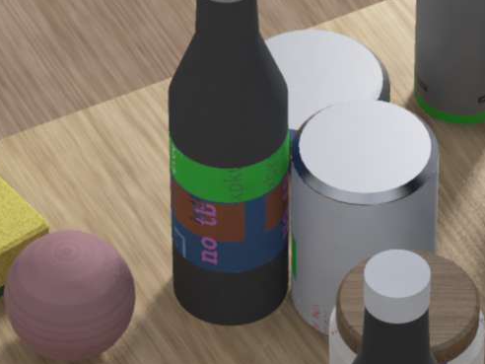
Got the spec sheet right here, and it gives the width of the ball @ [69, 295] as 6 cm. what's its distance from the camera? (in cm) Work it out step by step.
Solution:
True size = 6.0 cm (your figure)
Edges: (11, 325), (127, 266)
Apparent size = √((127 − 11)² + (325 − 266)²) = 130 px
Focal length ≈ 4630 px
Distance = focal length × true size / apparent size = 4630 × 6.0 / 130 = 213.7 cm
